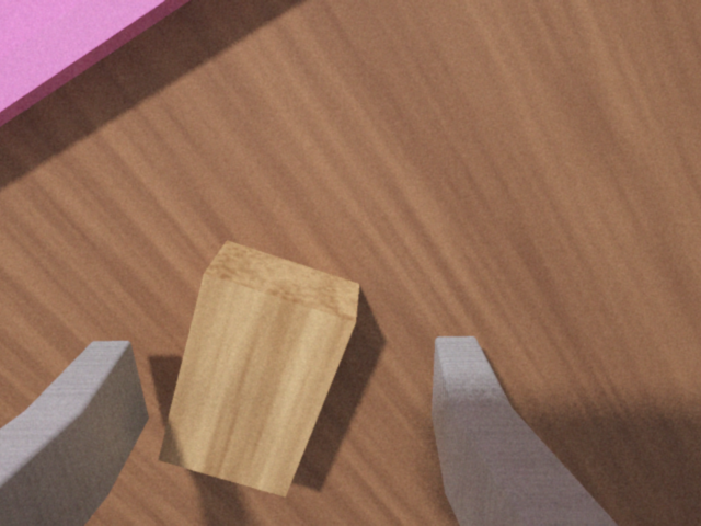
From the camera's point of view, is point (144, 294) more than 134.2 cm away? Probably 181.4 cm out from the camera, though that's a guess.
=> no
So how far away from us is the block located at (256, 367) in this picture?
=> about 10.6 cm
